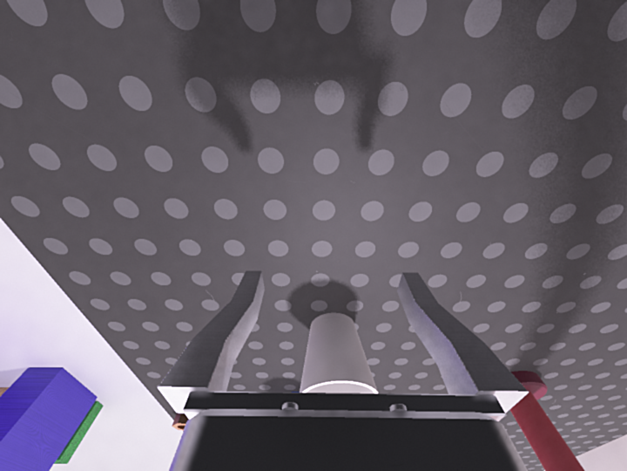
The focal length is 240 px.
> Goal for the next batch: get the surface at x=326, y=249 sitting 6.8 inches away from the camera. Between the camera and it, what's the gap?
9.2 inches
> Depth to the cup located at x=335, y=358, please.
9.3 inches
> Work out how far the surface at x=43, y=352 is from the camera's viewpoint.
61.7 inches
